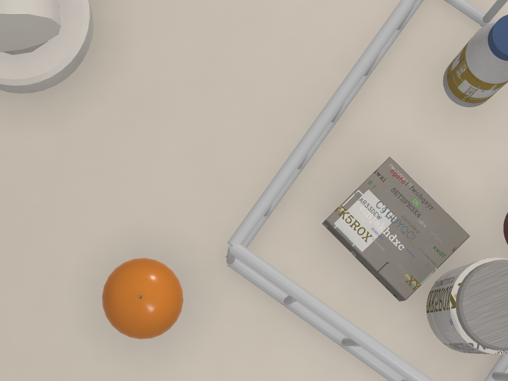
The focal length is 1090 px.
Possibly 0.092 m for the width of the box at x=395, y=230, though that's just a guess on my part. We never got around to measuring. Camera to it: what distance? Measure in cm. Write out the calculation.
Real size ≈ 8.7 cm
Opposite edges: (355, 189), (436, 270)
Apparent size = √((436 - 355)² + (270 - 189)²) = 115 px
Depth = focal length × real size / apparent size = 1090 × 8.7 / 115 = 82.5 cm
